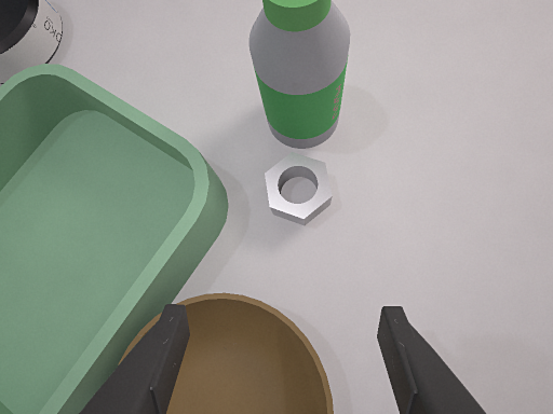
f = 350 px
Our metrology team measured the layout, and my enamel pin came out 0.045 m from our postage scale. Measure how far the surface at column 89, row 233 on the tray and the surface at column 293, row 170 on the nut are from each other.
Around 0.146 m

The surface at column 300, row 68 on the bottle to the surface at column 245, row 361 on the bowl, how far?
Around 0.166 m

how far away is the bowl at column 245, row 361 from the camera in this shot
Around 0.207 m

